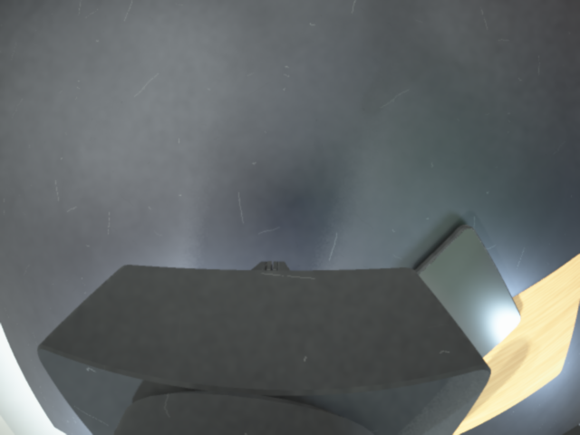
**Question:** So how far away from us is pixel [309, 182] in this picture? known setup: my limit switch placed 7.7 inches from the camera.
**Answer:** 8 inches

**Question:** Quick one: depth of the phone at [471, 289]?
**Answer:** 8.3 inches

